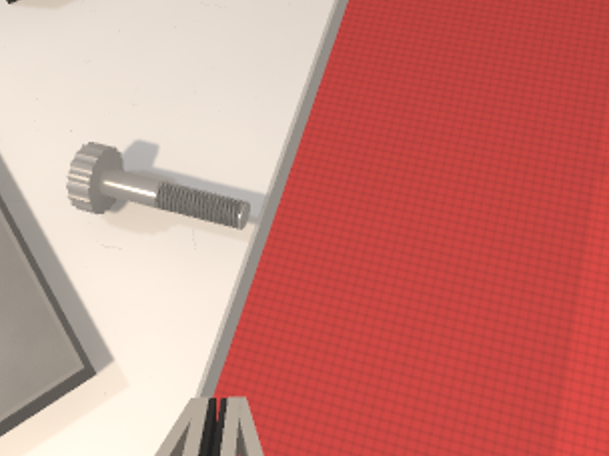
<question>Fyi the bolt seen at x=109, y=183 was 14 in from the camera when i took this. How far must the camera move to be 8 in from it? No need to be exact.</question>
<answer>6 in</answer>
